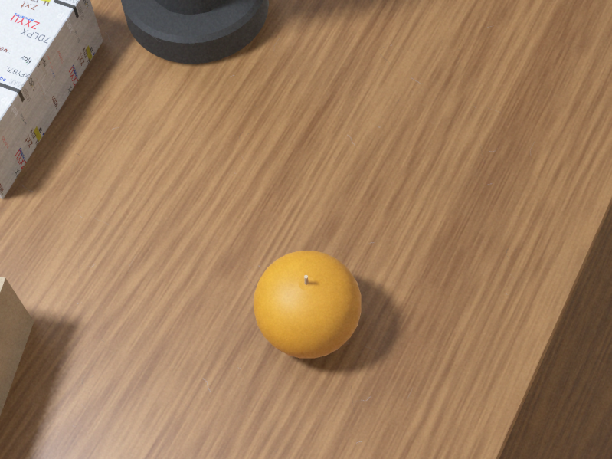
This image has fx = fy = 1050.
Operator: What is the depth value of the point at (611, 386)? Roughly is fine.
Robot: In camera coordinates, the point at (611, 386) has a depth of 160 cm.
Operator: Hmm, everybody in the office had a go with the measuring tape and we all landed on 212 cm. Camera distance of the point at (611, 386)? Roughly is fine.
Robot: The camera is separated from the point at (611, 386) by 212 cm.
